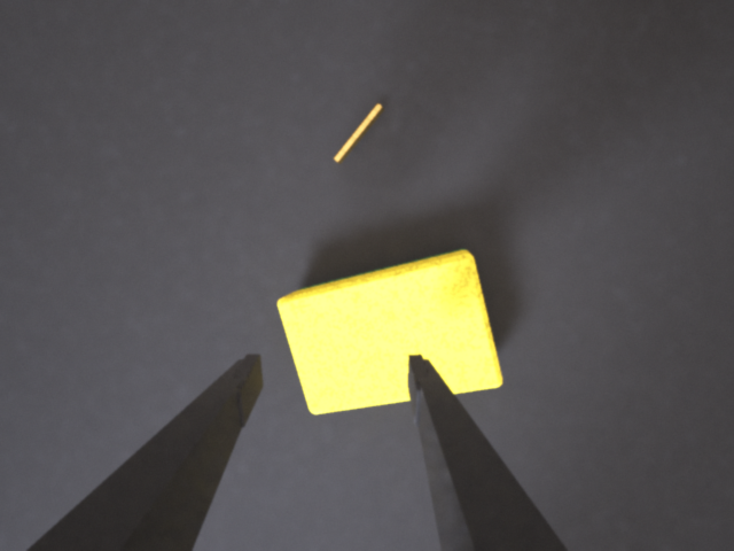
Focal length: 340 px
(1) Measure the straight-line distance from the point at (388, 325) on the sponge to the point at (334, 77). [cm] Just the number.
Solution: 11.7
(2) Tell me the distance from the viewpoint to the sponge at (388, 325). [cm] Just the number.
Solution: 14.6
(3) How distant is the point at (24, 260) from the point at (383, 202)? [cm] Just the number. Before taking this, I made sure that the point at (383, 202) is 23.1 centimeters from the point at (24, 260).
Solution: 23.1
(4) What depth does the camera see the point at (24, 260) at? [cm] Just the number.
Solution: 21.6
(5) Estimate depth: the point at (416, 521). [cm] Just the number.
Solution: 18.9
